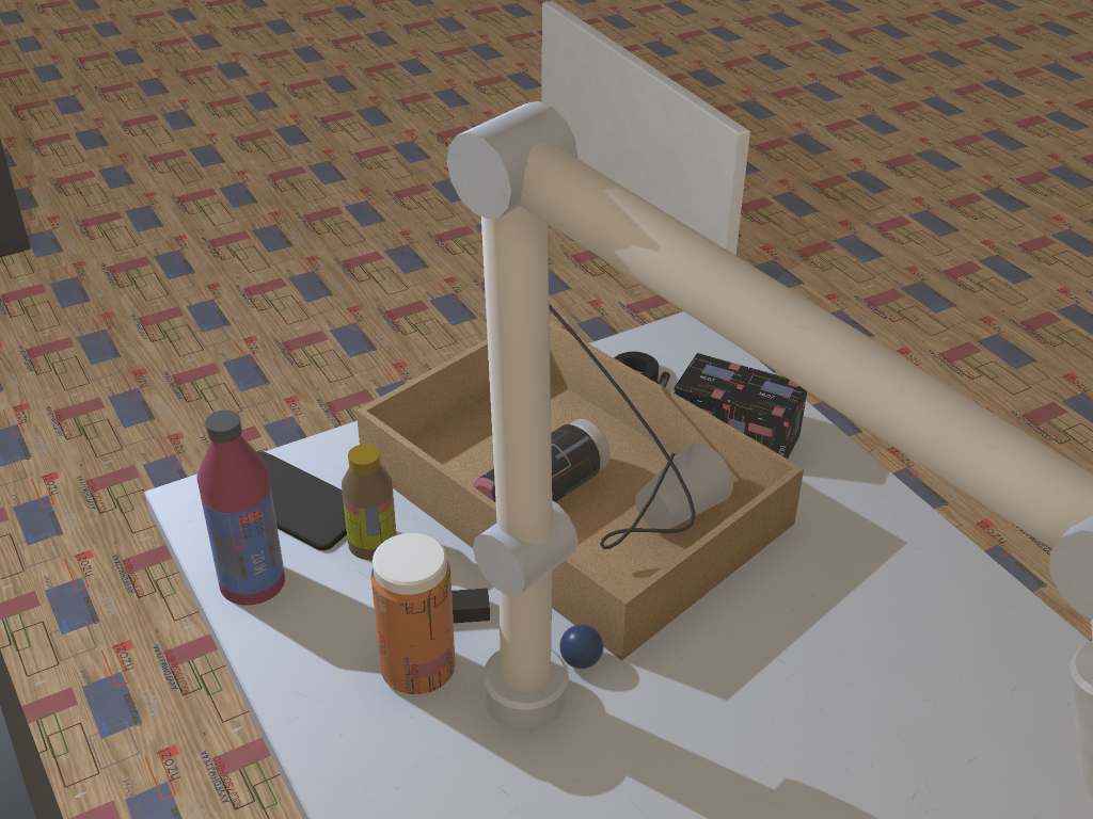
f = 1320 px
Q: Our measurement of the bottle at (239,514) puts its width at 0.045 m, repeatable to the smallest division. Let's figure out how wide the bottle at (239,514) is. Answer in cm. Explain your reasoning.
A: Actual span ≈ 4.5 cm (as stated)
There's nothing to calculate: the width is 4.5 cm.
